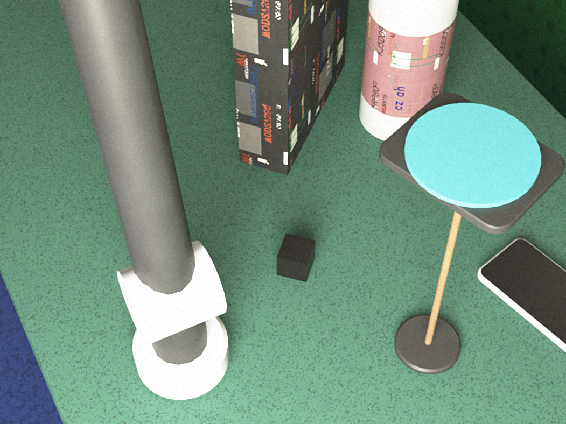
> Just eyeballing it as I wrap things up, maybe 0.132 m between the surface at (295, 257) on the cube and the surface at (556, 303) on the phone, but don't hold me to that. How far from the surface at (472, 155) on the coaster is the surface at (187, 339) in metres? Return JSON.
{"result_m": 0.296}
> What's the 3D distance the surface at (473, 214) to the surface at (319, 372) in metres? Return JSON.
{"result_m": 0.289}
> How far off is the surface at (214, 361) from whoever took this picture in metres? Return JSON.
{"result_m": 0.849}
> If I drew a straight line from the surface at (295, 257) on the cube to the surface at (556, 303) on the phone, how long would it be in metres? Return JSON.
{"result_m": 0.252}
